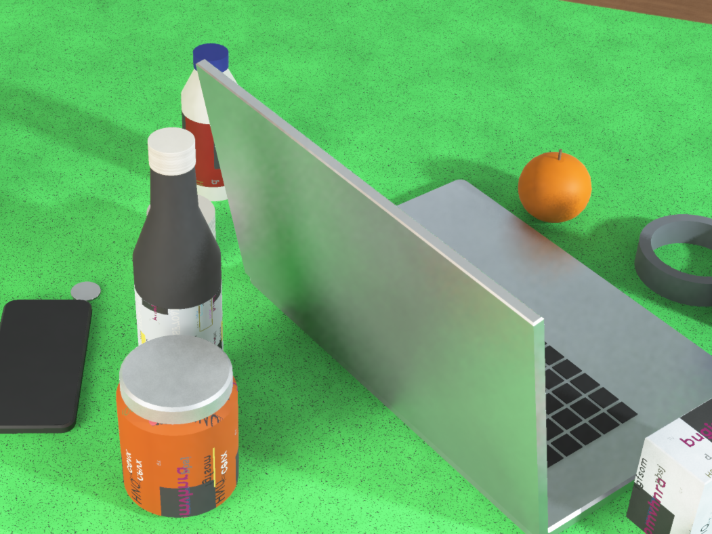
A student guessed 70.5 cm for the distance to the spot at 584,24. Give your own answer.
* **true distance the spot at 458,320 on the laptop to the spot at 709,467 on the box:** 19.2 cm
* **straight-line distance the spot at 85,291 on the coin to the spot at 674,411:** 47 cm
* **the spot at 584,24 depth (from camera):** 150.6 cm
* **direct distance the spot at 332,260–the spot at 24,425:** 25.1 cm
